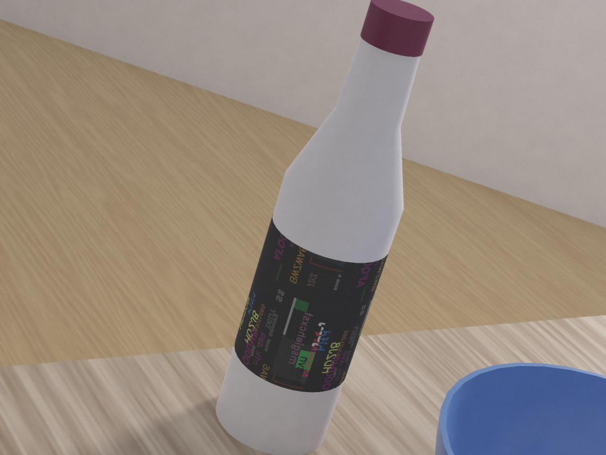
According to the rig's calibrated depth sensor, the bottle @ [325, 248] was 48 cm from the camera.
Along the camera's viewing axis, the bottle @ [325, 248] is 48 cm out.
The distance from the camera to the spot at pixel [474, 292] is 253.3 cm.
